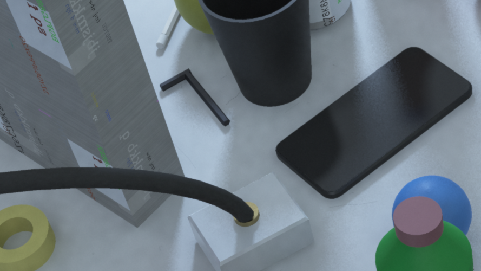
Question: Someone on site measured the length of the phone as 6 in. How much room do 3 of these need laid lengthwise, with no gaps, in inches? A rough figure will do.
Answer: It works out to 18 in.

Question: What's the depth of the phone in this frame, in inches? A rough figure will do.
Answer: Depth: 41 in.

